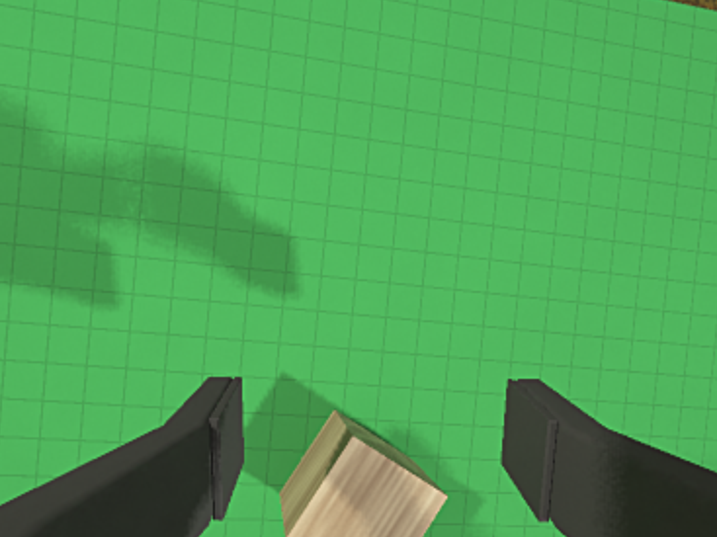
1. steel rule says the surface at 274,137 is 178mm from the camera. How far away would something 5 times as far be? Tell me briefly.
That would be 890mm.
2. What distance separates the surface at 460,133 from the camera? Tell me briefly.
That's 191mm.
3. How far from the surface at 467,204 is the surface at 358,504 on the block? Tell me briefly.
Straight line: 109mm.
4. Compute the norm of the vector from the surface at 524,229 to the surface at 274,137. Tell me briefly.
It comes to 96mm.
